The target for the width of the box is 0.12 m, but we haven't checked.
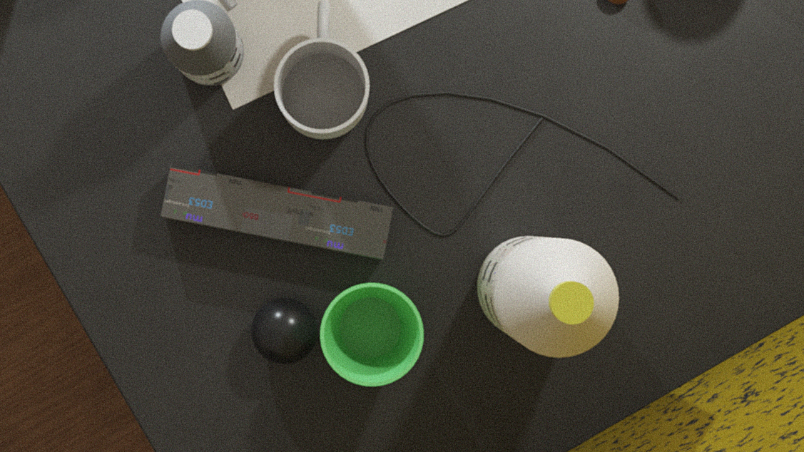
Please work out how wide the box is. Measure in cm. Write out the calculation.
Depth ≈ 152.4 cm
Opposite edges: (271, 237), (281, 186)
Size in pixels = √((281 − 271)² + (237 − 186)²) = 52 px
Focal length ≈ 1810 px
Real size = depth × size in pixels / focal length = 152.4 × 52 / 1810 = 4.4 cm
